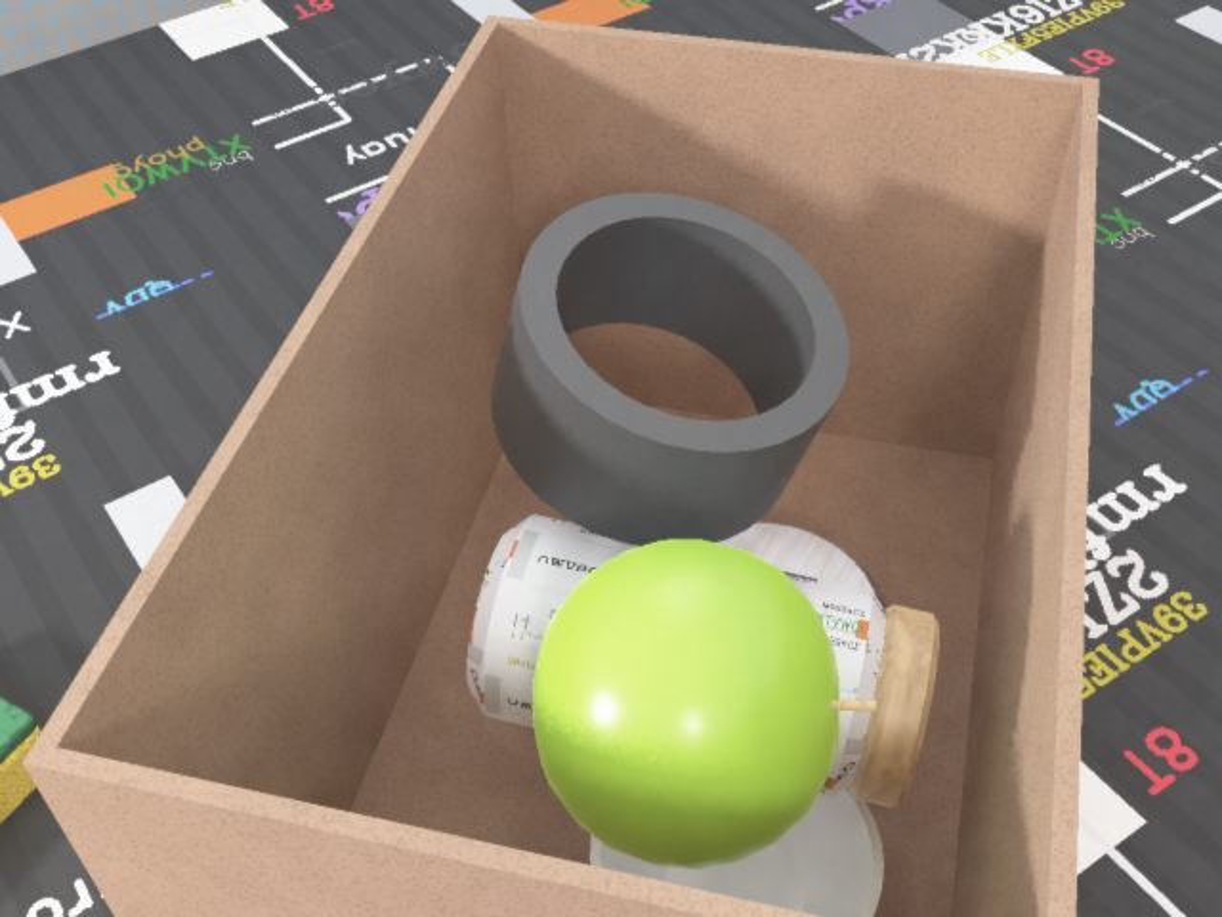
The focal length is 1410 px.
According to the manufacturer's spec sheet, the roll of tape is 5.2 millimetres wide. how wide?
I think there's been a mix-up: it looks like 90 millimetres, not 5.2 millimetres.
